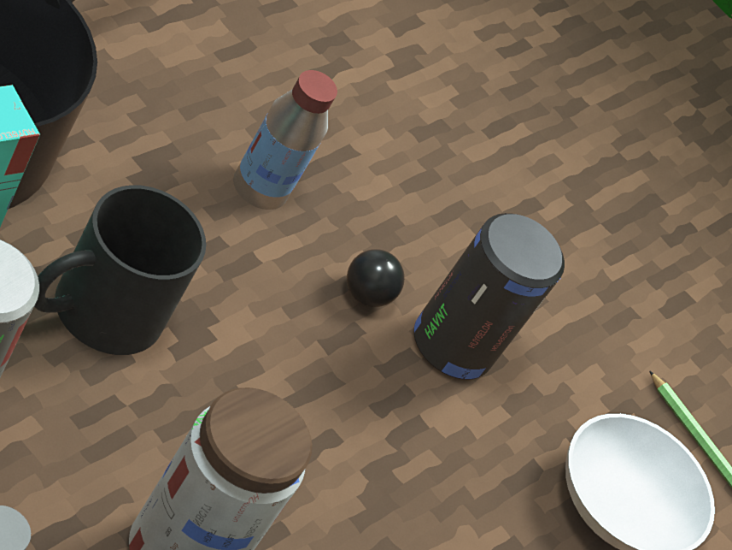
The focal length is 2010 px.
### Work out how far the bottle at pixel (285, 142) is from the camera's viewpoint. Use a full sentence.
The bottle at pixel (285, 142) is at a depth of 1.45 meters.

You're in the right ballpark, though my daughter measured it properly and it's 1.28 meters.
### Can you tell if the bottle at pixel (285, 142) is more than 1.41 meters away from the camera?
No

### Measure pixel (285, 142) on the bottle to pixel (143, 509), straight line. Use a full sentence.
The 3D distance between pixel (285, 142) on the bottle and pixel (143, 509) comes to 0.29 meters.

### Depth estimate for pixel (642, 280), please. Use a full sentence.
The depth of pixel (642, 280) is 1.44 meters.

